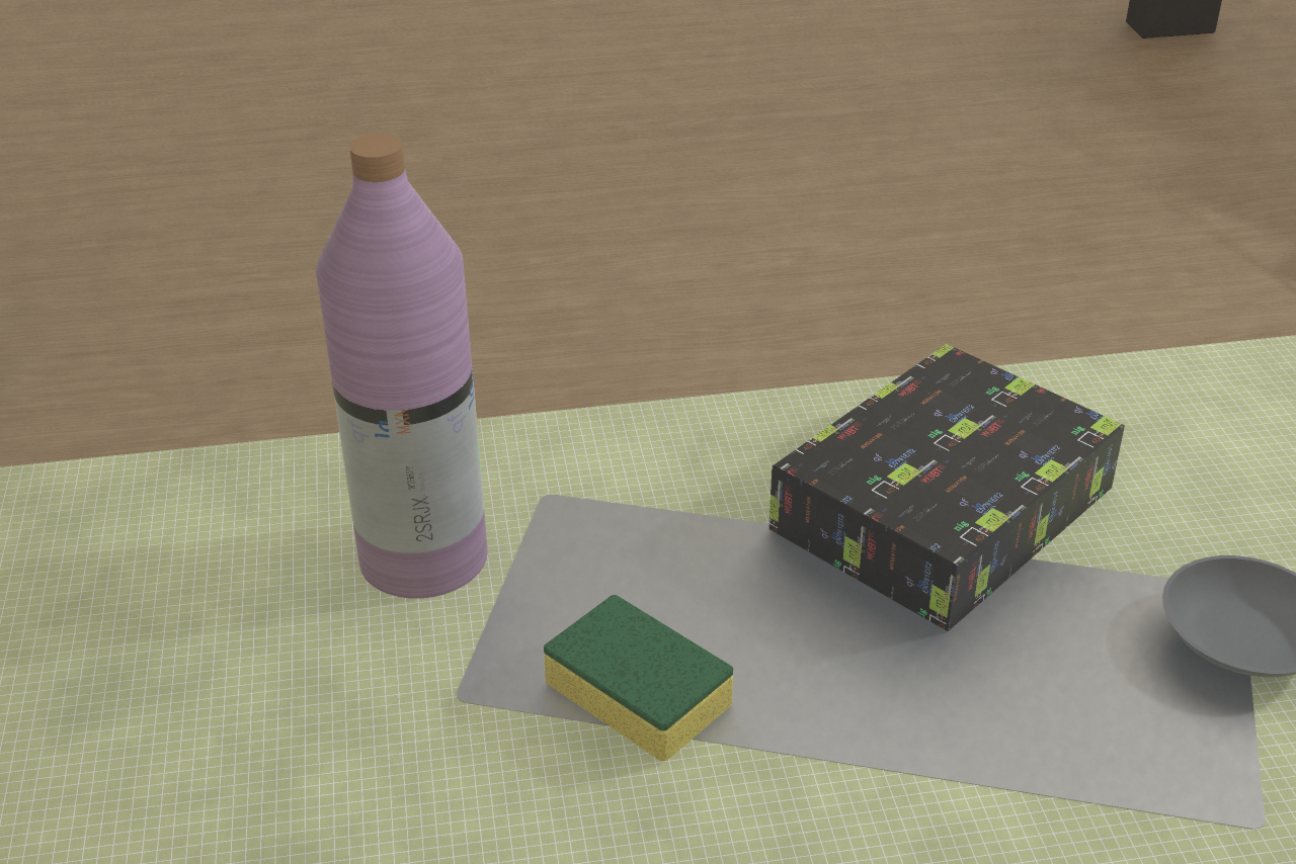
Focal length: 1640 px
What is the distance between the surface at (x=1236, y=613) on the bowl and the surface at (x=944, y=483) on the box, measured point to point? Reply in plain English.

As the crow flies, the surface at (x=1236, y=613) on the bowl to the surface at (x=944, y=483) on the box is 8.1 inches.

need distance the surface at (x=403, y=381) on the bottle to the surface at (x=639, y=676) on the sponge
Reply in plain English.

From the surface at (x=403, y=381) on the bottle to the surface at (x=639, y=676) on the sponge it is 8.9 inches.

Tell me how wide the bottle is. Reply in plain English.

In reality, the bottle is 3.3 inches wide.

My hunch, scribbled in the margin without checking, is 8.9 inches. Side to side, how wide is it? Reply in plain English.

The width across the bottle works out to 3.3 inches.

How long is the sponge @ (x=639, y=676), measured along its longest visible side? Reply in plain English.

The true length of the sponge @ (x=639, y=676), not its pixel size, is 4.2 inches.

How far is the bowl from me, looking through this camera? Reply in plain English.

The camera is separated from the bowl by 42.1 inches.

